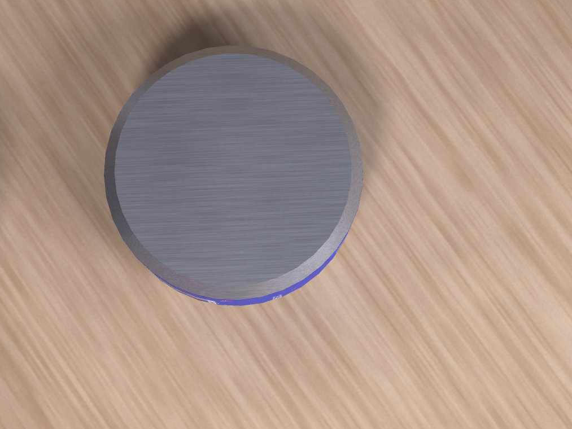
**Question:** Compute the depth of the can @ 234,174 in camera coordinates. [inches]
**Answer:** Measured from the camera, the can @ 234,174 is 14.3 in away.

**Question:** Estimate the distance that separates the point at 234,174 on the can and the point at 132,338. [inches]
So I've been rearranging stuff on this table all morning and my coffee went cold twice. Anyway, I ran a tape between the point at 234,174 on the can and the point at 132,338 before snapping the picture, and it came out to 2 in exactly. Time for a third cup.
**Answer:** The 3D distance between the point at 234,174 on the can and the point at 132,338 comes to 2 in.

